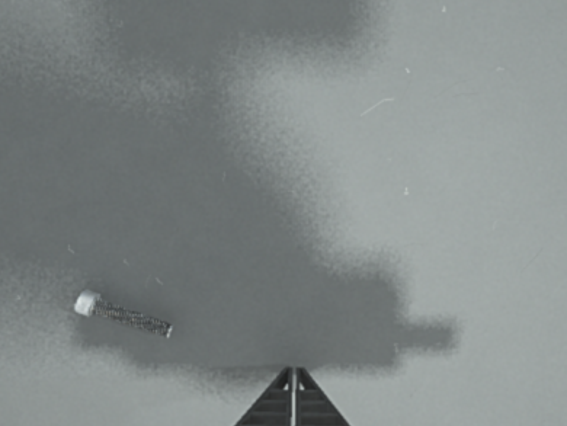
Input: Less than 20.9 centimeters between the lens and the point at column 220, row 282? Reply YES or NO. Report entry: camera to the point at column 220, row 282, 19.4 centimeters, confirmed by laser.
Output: YES
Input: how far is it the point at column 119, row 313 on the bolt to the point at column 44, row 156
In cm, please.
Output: 7.1
